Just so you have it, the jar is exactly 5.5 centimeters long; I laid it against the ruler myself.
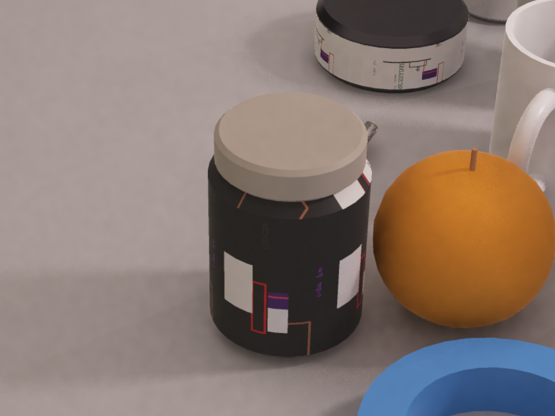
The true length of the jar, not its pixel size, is 5.5 centimeters.
